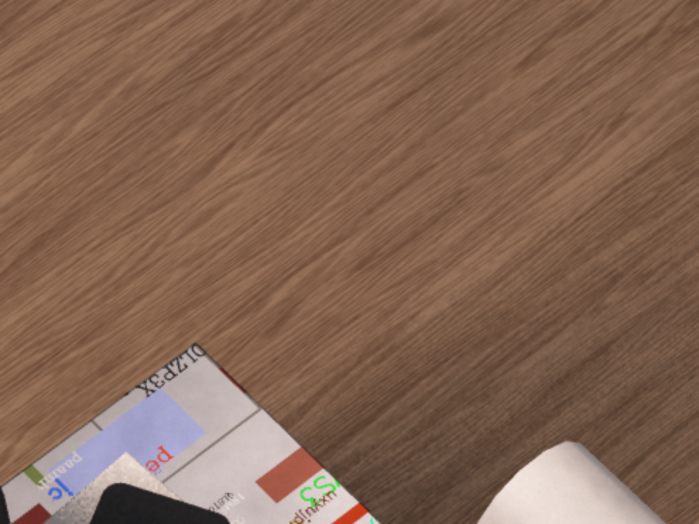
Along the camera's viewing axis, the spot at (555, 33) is 15.9 ft out.
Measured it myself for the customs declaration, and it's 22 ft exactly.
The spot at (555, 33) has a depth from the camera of 22 ft.
